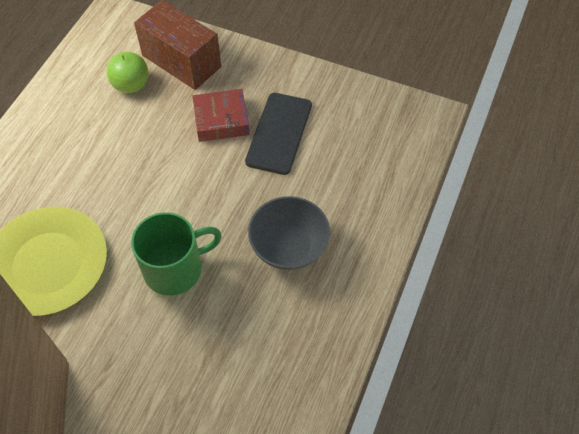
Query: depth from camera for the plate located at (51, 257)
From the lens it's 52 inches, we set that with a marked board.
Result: The depth is 52 inches.
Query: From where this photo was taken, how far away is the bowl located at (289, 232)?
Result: The depth is 53 inches.
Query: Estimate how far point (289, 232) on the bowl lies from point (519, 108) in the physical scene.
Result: 71.5 inches
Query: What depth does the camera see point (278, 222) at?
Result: 53.1 inches from the camera.
